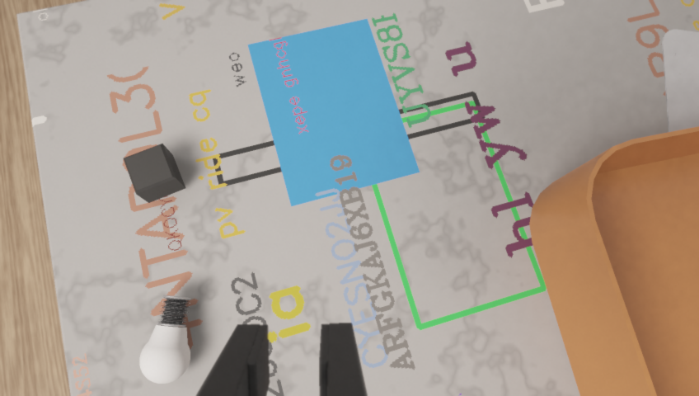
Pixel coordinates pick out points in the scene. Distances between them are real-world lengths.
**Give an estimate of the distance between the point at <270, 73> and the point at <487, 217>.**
They're about 5.9 inches apart.

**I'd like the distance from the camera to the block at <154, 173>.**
Maybe 9.2 inches.

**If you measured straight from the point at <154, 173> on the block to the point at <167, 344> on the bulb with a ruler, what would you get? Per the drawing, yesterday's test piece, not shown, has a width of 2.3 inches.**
Roughly 3.3 inches in a straight line.

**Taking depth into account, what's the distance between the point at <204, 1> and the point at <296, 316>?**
It's about 7.7 inches.

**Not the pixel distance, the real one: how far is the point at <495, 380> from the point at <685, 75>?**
Roughly 8.8 inches in a straight line.

